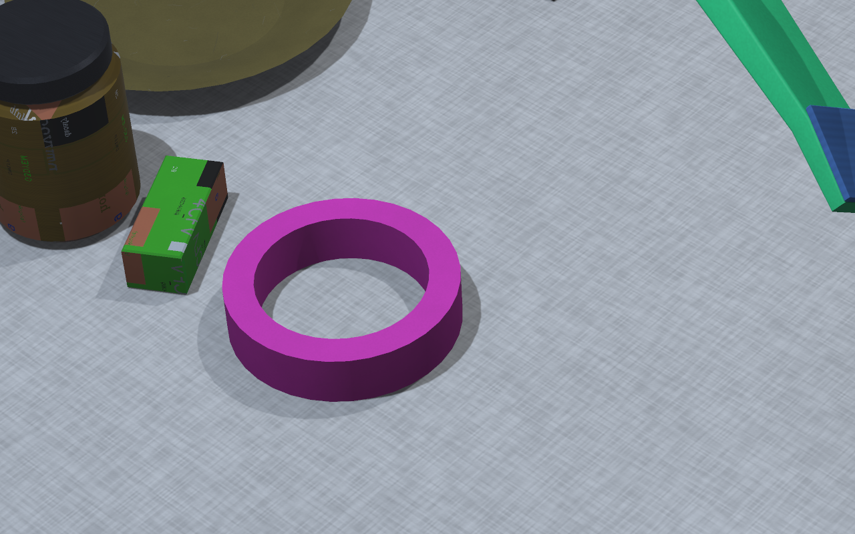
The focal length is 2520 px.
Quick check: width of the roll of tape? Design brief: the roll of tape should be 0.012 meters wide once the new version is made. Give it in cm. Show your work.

Distance from the camera ≈ 107.6 cm
Opposite edges: (225, 316), (461, 283)
Size in pixels = √((461 - 225)² + (316 - 283)²) = 238 px
Real size = distance from the camera × size in pixels / focal length = 107.6 × 238 / 2520 = 10.2 cm
